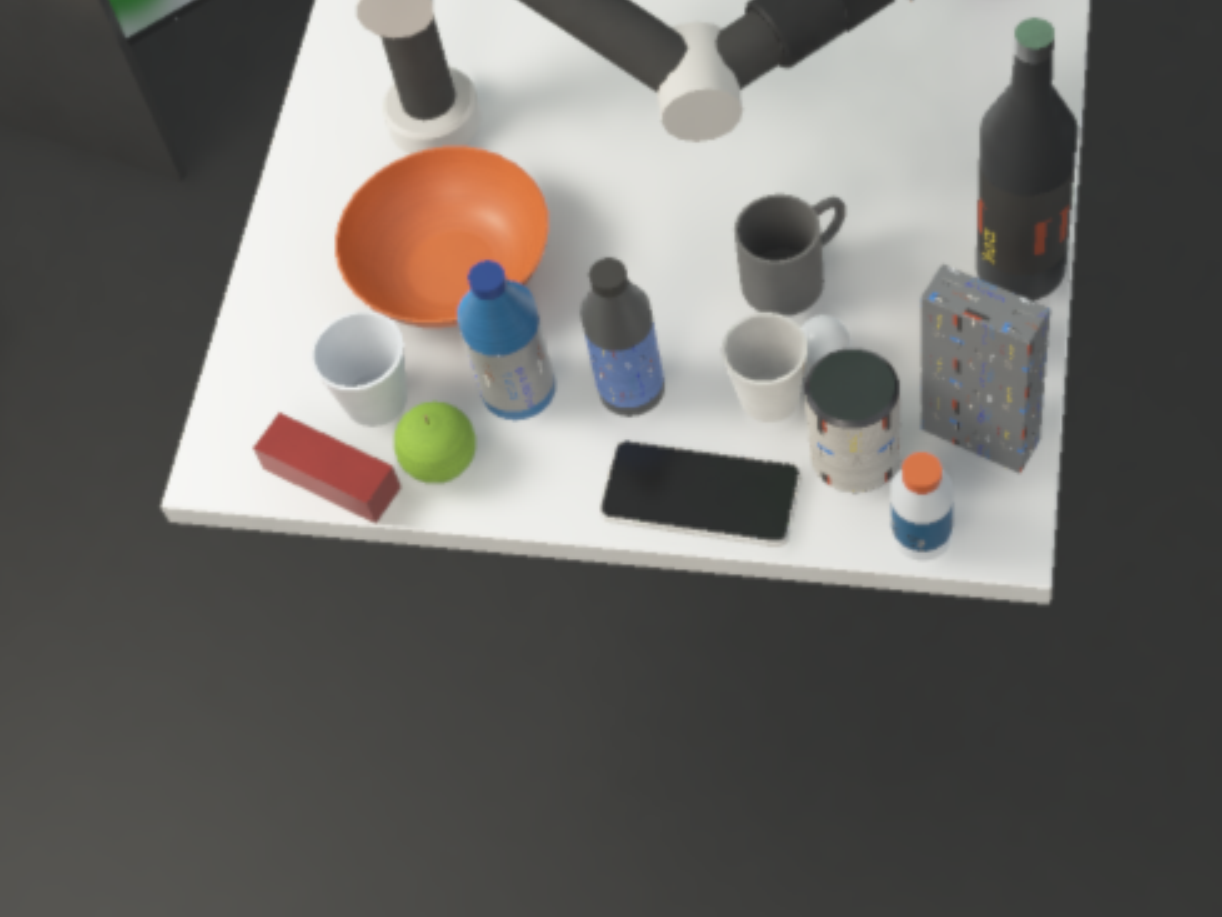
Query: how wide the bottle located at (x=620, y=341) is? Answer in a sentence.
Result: I'd put it at 0.05 m.
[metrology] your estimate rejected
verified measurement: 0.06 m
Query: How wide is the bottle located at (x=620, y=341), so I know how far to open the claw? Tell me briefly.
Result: 0.06 m wide.
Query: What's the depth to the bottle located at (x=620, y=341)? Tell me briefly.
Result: Depth: 2.05 m.
